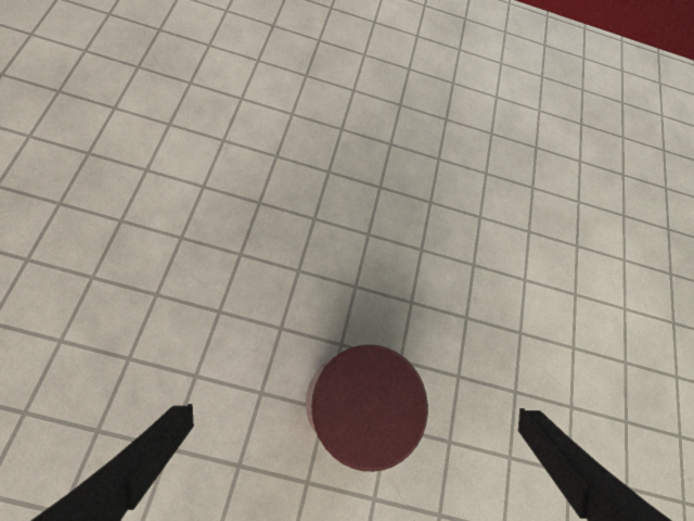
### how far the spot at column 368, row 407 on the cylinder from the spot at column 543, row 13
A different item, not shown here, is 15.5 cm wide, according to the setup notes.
32.5 cm

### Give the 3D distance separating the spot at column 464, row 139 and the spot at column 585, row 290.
11.7 cm

